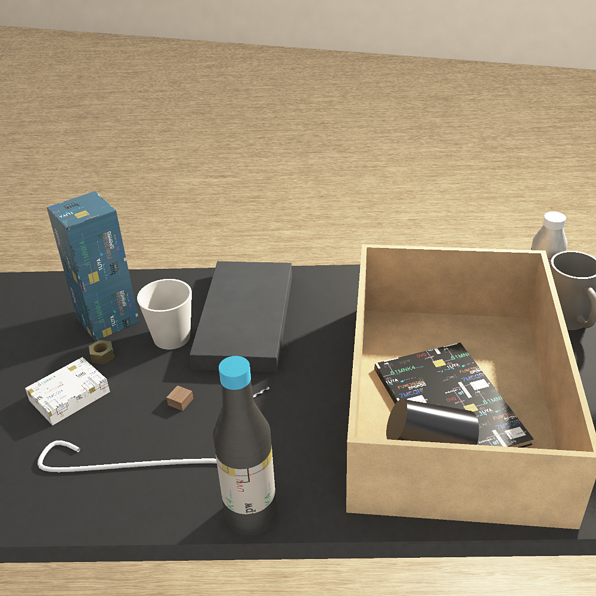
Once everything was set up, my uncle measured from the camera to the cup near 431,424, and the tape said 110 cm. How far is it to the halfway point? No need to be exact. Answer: 55 cm
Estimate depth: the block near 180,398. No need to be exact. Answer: Around 131 cm
